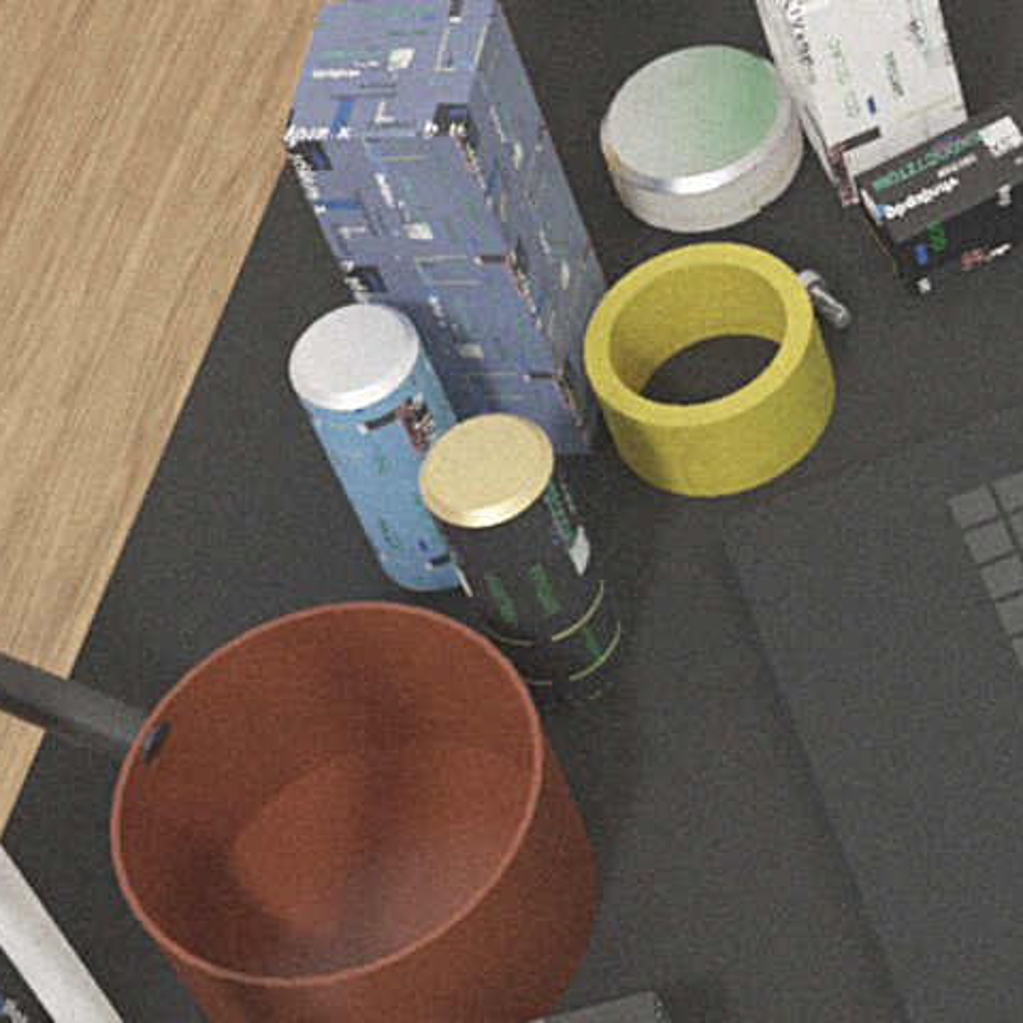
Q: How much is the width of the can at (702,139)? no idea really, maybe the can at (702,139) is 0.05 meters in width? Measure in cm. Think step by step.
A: Depth ≈ 169.1 cm
Edges: (610, 169), (794, 108)
Span in the image = √((794 - 610)² + (169 - 108)²) = 194 px
Focal length ≈ 3890 px
Physical span = depth · span in the image / focal length = 169.1 · 194 / 3890 = 8.4 cm
